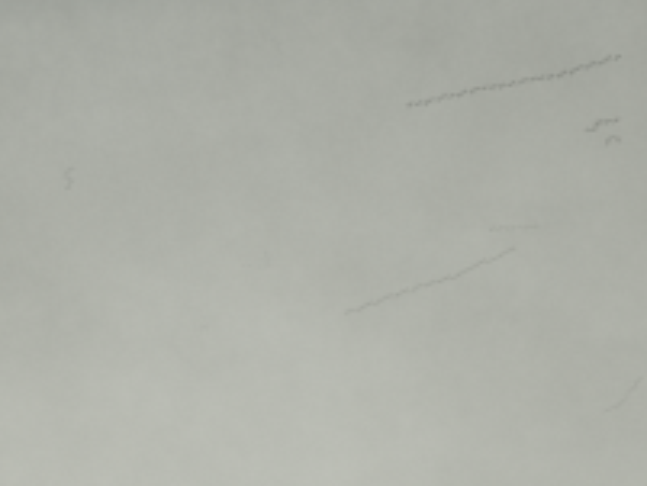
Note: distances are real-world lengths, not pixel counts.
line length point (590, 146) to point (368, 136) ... 0.03 metres
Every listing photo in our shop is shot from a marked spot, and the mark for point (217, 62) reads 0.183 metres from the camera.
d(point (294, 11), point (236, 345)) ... 0.057 metres
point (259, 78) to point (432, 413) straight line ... 0.065 metres
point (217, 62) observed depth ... 0.183 metres
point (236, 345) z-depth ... 0.212 metres
